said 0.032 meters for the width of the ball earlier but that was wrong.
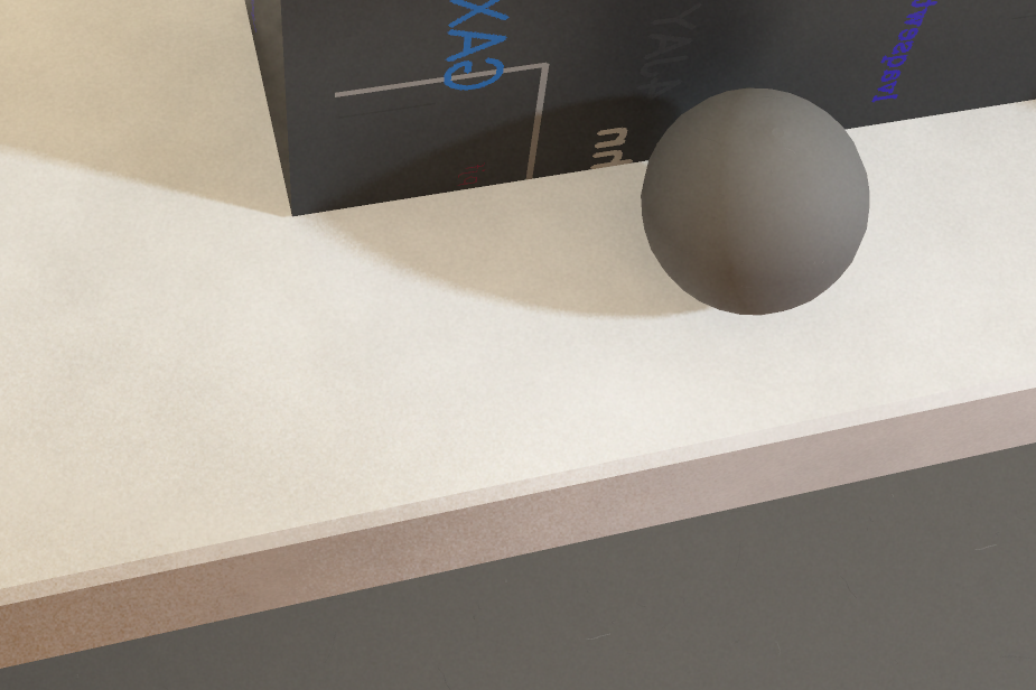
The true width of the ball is 0.038 meters.
